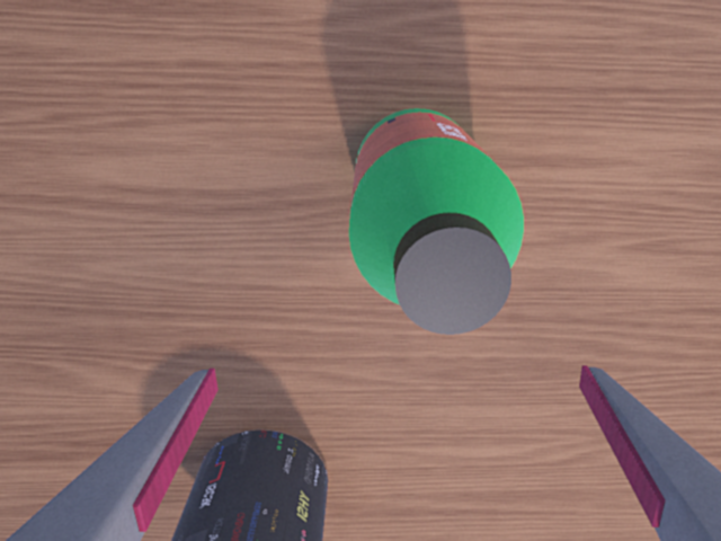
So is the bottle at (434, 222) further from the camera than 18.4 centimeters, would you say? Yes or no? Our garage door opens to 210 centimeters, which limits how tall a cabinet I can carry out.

no

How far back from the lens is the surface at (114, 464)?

I'd say 9.3 centimeters.

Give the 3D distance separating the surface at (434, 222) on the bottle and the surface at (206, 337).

About 18.9 centimeters apart.

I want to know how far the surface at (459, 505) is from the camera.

Somewhere near 33.9 centimeters.

